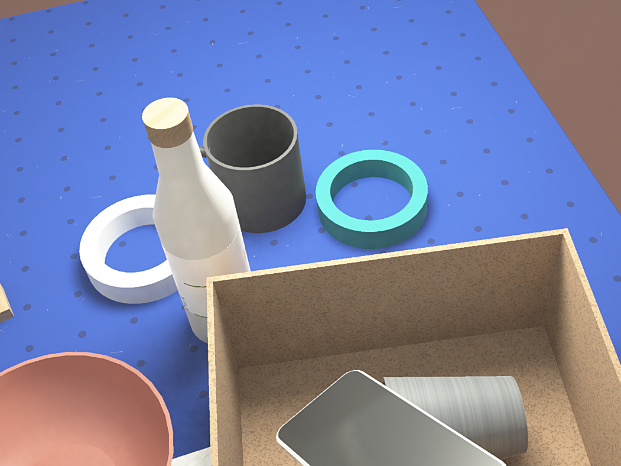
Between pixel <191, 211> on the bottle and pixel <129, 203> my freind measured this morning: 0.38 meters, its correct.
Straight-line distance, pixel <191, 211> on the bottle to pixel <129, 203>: 0.38 meters.
